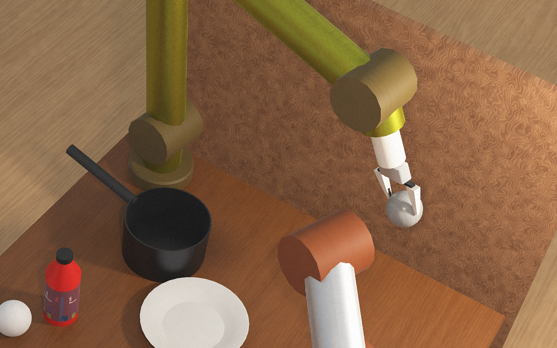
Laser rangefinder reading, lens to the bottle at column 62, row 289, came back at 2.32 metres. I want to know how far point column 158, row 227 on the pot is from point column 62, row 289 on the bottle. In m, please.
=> ~0.33 metres
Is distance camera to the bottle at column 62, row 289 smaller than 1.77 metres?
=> No
